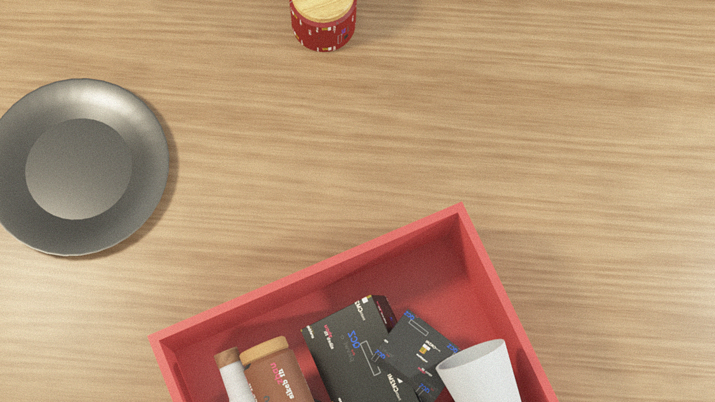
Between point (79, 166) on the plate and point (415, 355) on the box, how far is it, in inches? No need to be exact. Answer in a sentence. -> Taking depth into account, point (415, 355) on the box and point (79, 166) on the plate are 20in apart.
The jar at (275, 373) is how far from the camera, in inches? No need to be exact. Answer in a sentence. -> Seen from the camera, the jar at (275, 373) lies at a depth of 46in.
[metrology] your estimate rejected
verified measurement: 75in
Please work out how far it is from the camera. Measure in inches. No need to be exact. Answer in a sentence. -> In camera coordinates, the jar at (275, 373) has a depth of 75in.
